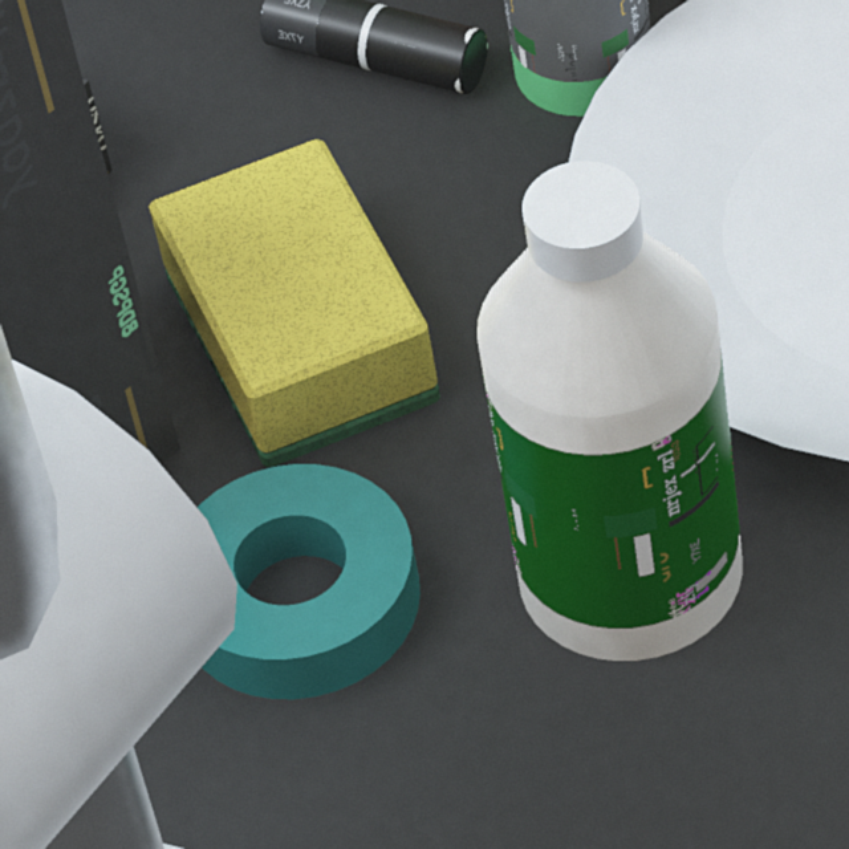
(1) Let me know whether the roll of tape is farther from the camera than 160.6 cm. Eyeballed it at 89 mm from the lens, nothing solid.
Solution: no
